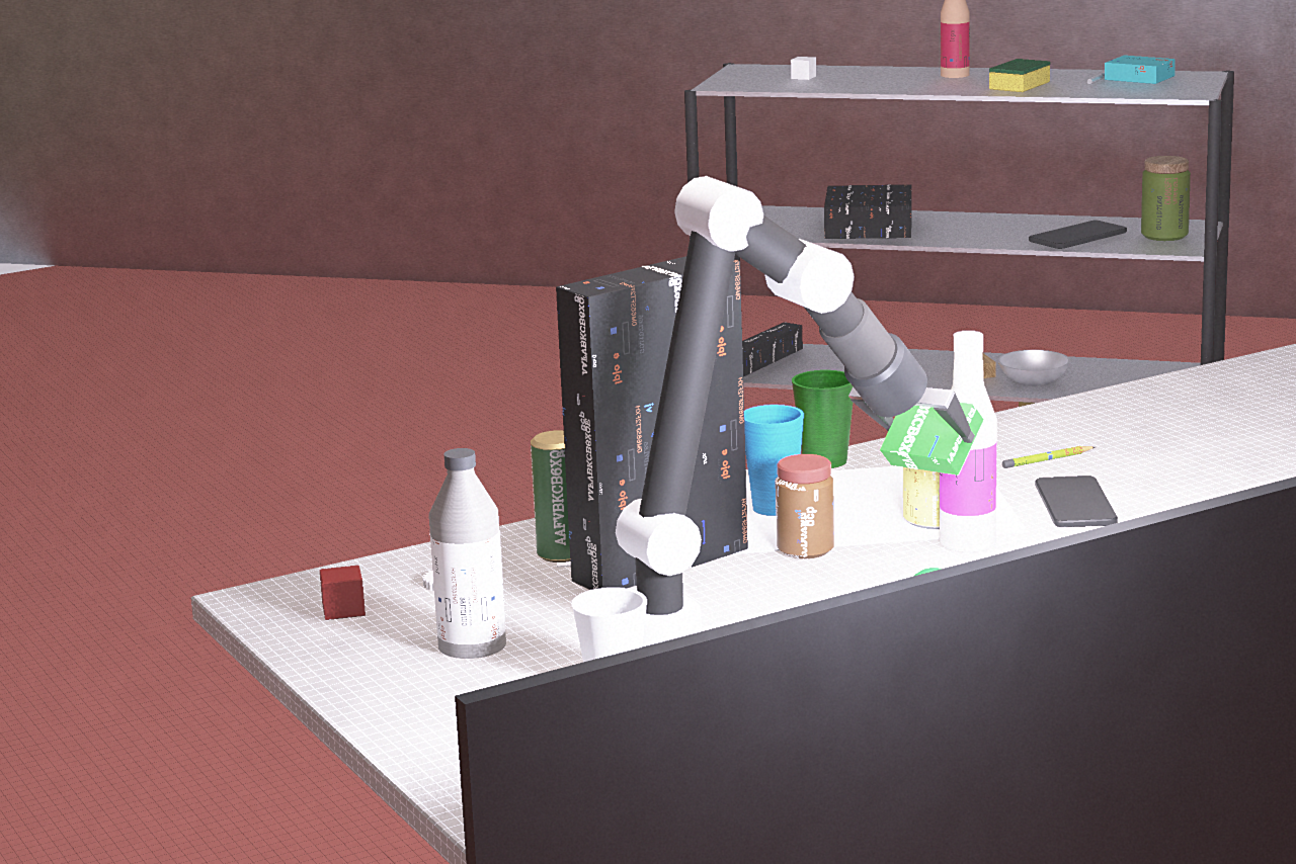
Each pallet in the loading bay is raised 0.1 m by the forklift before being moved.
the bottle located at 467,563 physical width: 0.07 m
